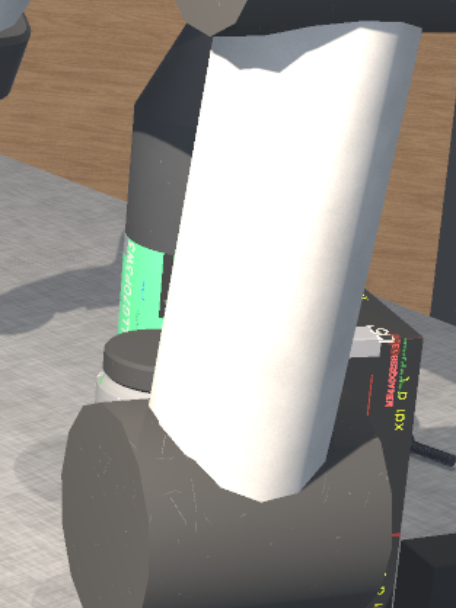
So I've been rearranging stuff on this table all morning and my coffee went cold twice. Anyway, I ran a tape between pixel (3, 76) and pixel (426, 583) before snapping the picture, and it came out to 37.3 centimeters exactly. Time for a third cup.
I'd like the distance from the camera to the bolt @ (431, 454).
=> 148.7 centimeters
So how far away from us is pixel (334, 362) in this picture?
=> 90.5 centimeters
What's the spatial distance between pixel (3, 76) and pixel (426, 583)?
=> 37.3 centimeters
